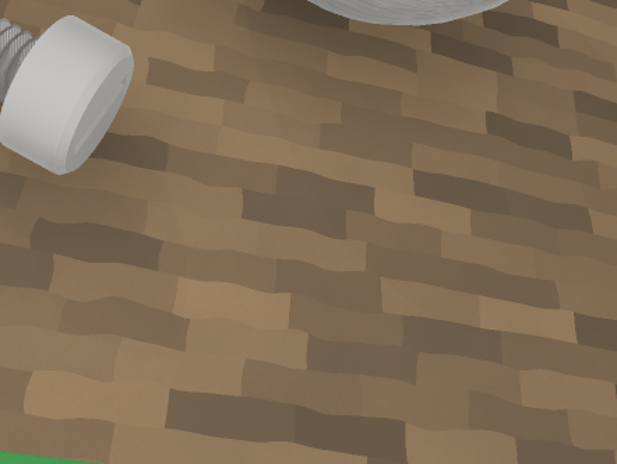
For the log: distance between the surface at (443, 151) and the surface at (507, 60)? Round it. 5 cm
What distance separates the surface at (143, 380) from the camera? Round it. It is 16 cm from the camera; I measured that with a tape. 16 cm
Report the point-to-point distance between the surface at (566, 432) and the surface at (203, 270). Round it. 11 cm
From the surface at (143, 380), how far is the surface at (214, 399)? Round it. 2 cm
